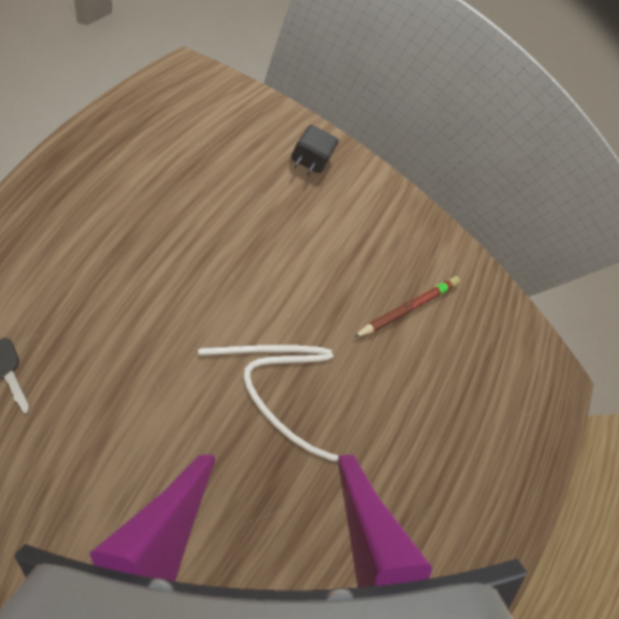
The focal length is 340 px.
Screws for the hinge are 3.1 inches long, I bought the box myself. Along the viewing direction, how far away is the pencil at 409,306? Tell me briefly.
Depth: 11.2 inches.
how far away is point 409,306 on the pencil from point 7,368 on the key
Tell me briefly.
roughly 12.5 inches
